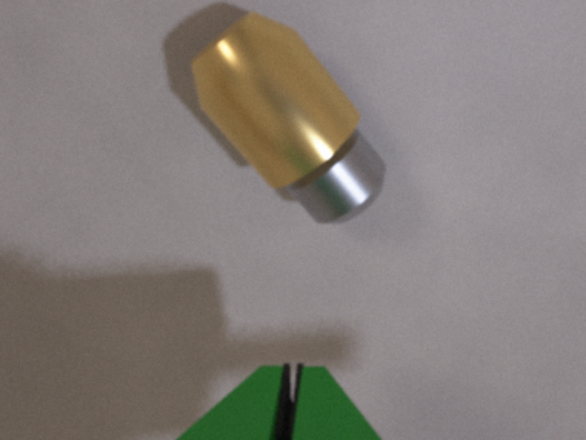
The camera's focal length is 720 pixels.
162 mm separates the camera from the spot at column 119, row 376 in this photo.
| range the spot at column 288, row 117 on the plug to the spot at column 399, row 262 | 51 mm. |
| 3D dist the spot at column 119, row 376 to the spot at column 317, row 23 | 87 mm. |
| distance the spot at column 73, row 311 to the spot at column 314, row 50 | 75 mm. |
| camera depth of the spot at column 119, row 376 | 162 mm. |
